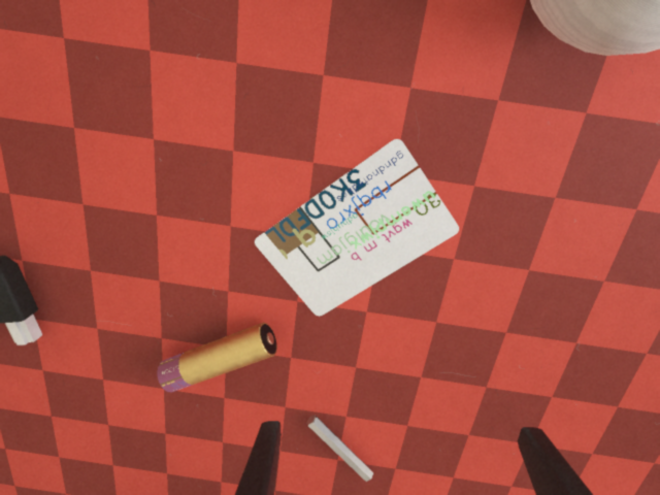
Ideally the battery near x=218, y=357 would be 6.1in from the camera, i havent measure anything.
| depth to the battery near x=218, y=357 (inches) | 8.3 |
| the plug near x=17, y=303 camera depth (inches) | 8.4 |
